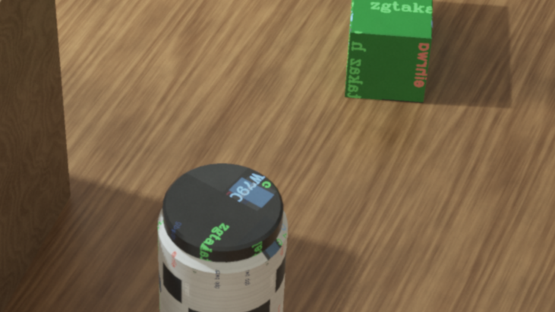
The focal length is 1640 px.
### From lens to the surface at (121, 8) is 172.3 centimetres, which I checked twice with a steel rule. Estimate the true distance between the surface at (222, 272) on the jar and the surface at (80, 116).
I get 38.8 centimetres.

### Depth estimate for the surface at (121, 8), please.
Based on your figure, 172.3 centimetres.

